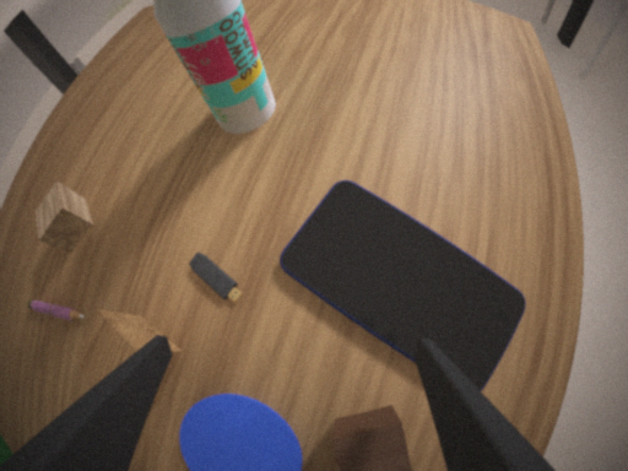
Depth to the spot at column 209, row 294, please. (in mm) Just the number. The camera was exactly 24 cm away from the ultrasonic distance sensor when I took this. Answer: 186
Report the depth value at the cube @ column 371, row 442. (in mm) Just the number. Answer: 113
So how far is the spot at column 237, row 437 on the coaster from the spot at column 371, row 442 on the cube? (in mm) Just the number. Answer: 91
